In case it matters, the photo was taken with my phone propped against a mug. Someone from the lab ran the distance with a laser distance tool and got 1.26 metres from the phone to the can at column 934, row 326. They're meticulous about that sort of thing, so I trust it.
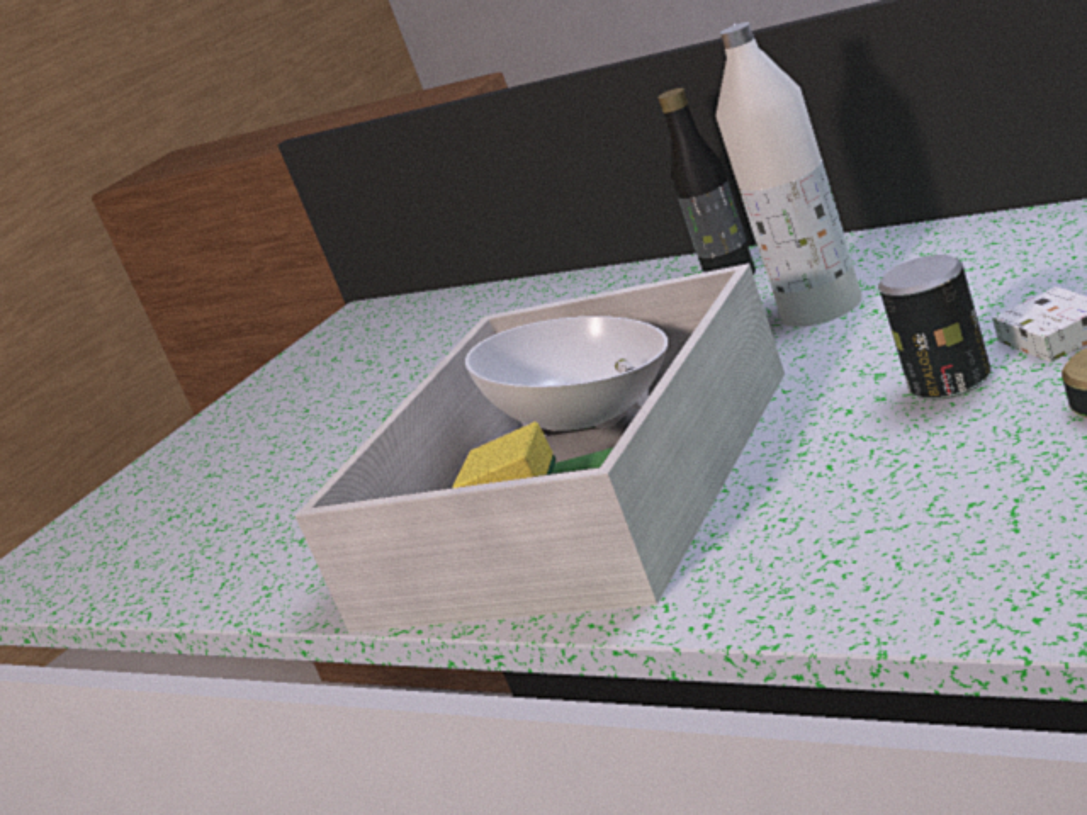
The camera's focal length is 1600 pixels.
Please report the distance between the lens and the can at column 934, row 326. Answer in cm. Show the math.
Distance from the camera: about 126.0 cm, as given
So the depth is 126.0 cm.
